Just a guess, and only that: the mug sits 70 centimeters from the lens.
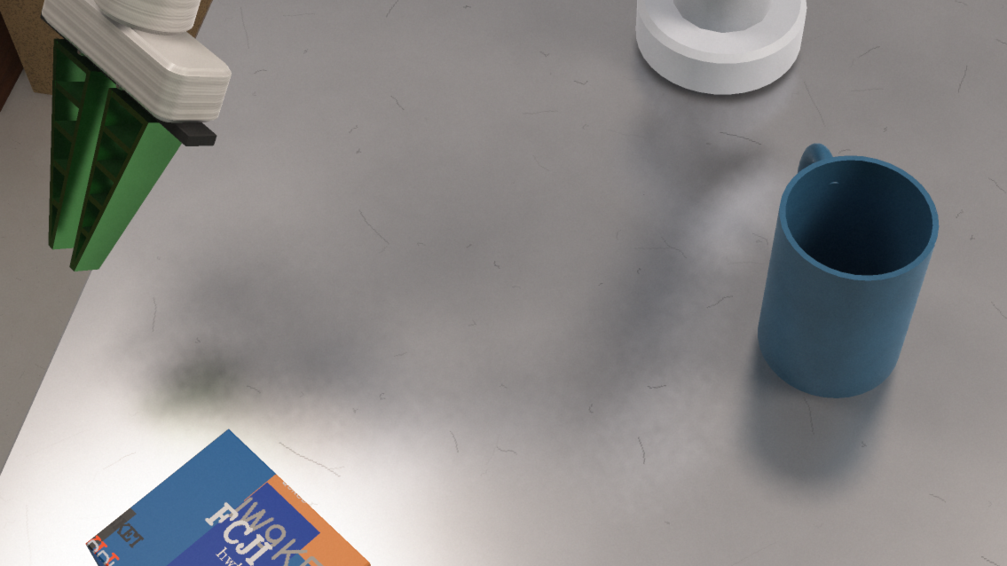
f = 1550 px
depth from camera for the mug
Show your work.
Actual size ≈ 7.5 cm
Edge pixels: (771, 253), (917, 300)
Size in the image = √((917 − 771)² + (300 − 253)²) = 153 px
Depth = focal length × actual size ÷ size in the image = 1550 × 7.5 ÷ 153 = 76.0 cm
